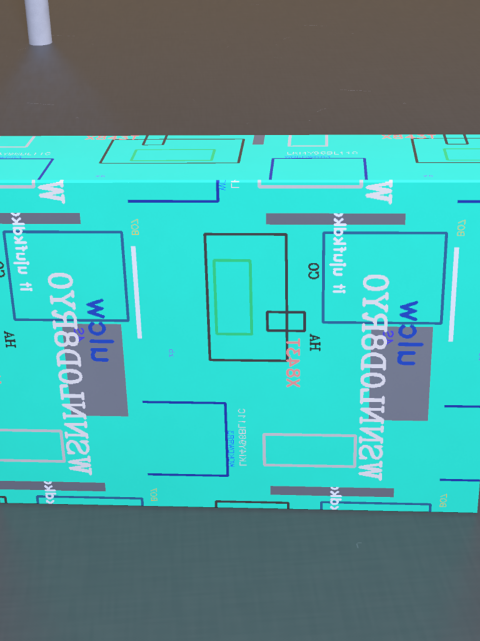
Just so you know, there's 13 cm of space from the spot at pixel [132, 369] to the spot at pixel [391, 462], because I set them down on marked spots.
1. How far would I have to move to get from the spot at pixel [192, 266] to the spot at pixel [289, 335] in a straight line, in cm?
about 5.4 cm
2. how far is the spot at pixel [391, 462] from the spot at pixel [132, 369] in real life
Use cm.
13 cm
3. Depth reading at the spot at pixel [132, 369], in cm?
about 52.2 cm
